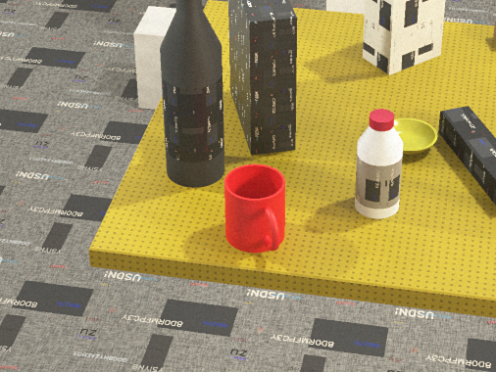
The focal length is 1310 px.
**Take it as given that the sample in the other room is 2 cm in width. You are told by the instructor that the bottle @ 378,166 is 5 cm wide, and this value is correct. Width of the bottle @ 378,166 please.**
The width of the bottle @ 378,166 is 5 cm.

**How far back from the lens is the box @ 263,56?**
Along the camera's viewing axis, the box @ 263,56 is 156 cm out.

